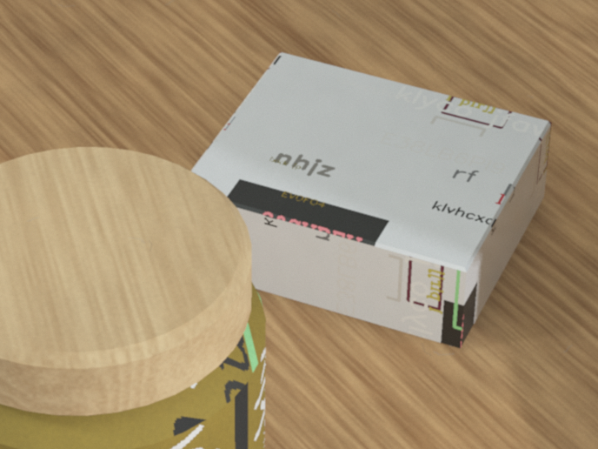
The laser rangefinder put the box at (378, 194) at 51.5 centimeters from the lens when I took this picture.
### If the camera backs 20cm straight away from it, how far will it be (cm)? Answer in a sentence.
Going by the figure you gave, it's 71.5cm.

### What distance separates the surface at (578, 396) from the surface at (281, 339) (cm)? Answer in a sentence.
In the real scene, the surface at (578, 396) and the surface at (281, 339) are separated by 6.7cm, point to point.

